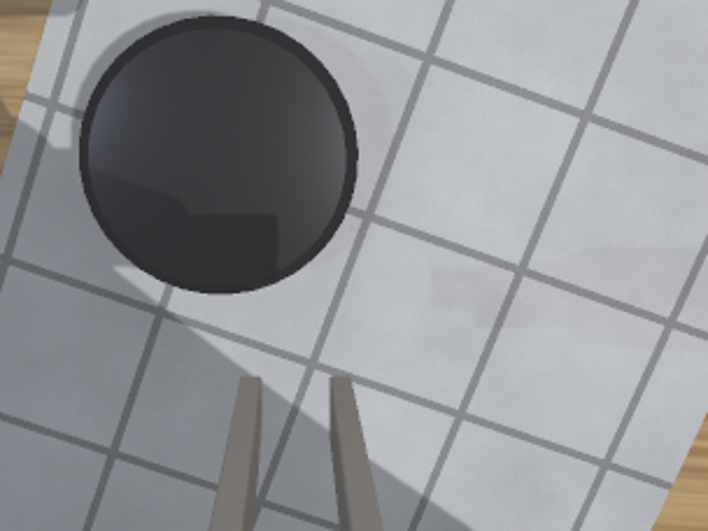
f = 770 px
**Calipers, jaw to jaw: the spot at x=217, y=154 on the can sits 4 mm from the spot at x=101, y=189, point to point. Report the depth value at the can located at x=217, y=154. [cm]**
22 centimetres

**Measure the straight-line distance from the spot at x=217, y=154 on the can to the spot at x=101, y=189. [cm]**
About 4 centimetres, going by the photo. Is 4 mm a typo?

